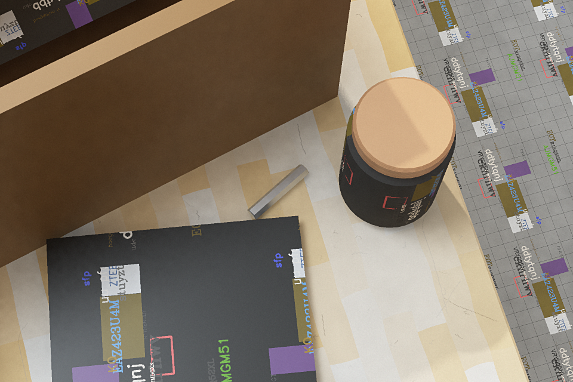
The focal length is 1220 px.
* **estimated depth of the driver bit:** 86 centimetres
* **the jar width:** 6.8 centimetres
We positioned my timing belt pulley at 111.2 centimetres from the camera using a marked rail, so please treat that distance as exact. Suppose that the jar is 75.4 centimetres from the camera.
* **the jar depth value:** 75.4 centimetres
